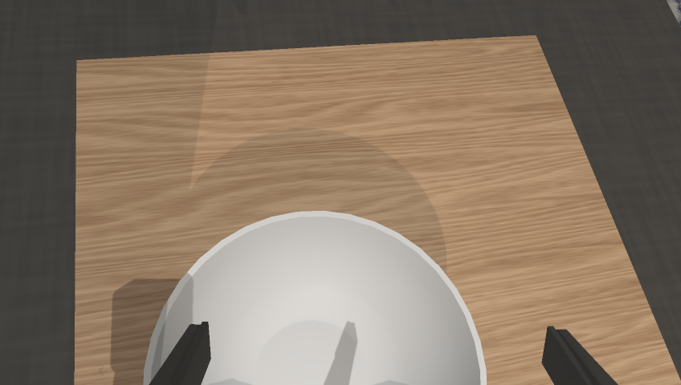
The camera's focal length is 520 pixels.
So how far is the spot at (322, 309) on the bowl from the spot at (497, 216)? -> About 13 cm
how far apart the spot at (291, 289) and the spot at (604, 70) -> About 29.7 cm
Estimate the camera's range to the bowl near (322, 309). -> About 28.9 cm
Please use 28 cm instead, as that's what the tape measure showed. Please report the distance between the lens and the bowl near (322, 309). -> 28 cm
